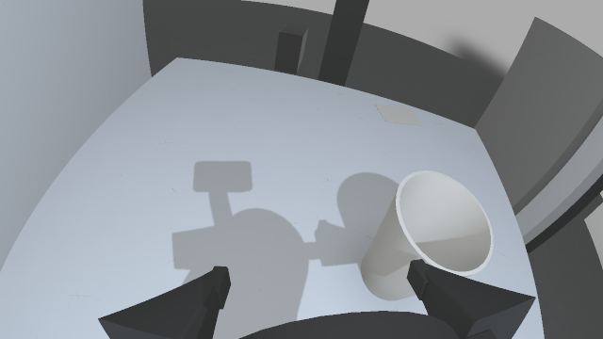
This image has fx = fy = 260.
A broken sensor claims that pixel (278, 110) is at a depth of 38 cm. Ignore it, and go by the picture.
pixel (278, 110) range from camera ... 38.2 cm
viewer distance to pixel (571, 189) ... 71.2 cm
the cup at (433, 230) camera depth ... 21.3 cm
